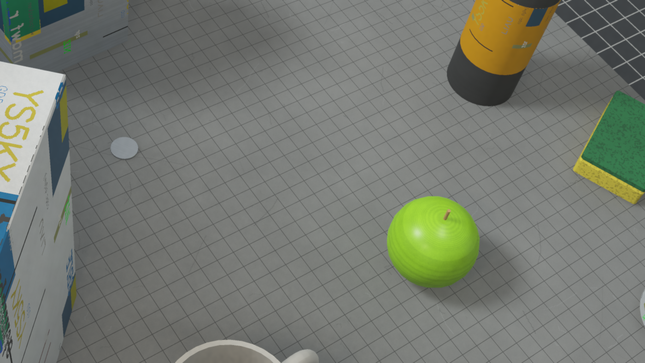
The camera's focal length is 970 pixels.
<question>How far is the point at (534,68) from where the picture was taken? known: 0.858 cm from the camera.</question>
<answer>I think there's been a mix-up: it looks like 0.858 m, not 0.858 cm.</answer>
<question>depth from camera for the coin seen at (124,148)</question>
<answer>Around 0.726 m.</answer>
